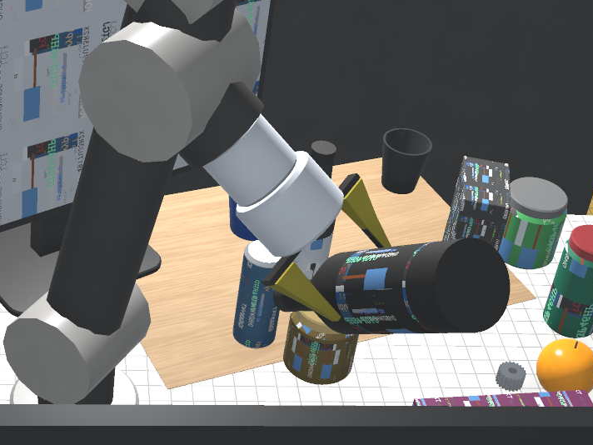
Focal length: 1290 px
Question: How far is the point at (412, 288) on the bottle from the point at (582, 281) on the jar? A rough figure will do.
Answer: 64 centimetres

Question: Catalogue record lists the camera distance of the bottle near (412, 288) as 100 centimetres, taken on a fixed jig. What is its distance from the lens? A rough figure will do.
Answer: 100 centimetres

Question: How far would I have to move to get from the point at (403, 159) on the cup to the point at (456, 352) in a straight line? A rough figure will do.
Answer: 33 centimetres

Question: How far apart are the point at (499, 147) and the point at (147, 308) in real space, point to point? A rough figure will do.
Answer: 97 centimetres

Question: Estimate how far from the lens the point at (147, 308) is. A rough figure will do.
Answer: 133 centimetres

